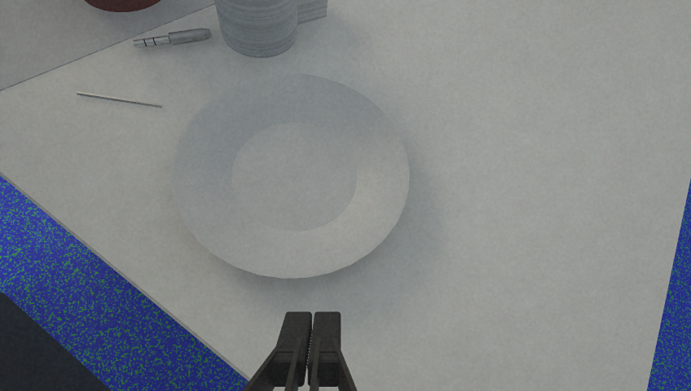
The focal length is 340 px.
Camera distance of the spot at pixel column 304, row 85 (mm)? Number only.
284
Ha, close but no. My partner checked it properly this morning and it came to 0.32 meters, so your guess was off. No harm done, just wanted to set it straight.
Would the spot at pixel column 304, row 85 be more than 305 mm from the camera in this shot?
Yep.
